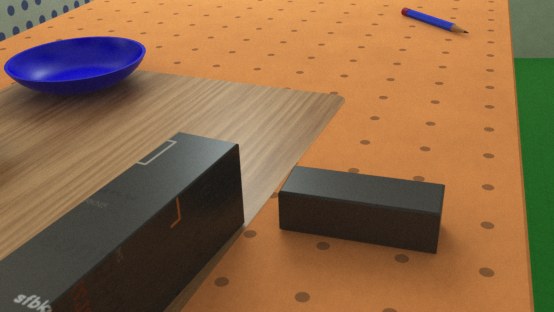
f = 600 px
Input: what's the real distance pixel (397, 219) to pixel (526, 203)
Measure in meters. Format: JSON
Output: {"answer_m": 1.654}
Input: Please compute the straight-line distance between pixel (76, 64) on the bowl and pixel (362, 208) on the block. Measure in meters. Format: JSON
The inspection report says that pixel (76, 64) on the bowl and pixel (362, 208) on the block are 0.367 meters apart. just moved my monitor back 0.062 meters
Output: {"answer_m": 0.367}
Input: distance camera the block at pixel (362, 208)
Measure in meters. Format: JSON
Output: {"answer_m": 0.305}
